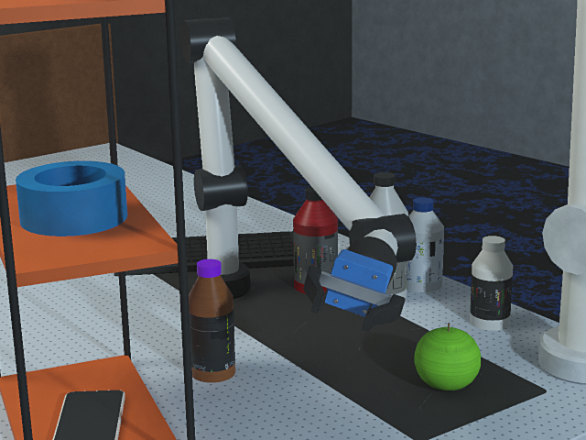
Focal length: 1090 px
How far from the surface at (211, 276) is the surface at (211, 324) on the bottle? Roughly 0.06m.
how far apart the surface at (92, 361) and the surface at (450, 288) Straight line: 0.56m.
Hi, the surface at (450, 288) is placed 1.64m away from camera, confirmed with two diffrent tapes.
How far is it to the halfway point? It works out to 0.82m.
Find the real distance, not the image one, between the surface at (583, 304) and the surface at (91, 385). It comes to 0.61m.
